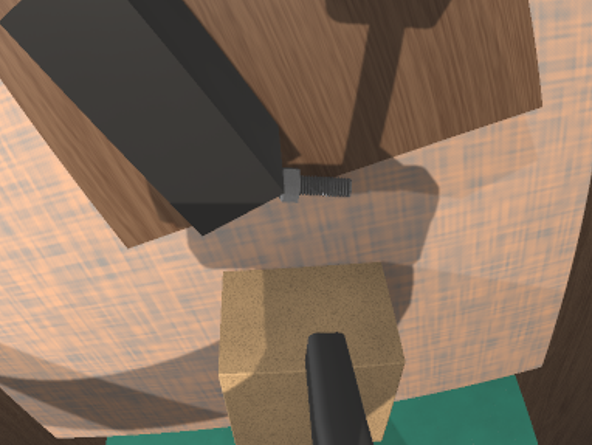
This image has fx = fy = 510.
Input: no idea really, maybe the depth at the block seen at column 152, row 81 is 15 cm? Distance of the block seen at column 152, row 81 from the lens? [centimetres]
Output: about 18.8 cm
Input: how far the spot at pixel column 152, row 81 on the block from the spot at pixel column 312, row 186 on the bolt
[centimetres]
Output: about 12.4 cm
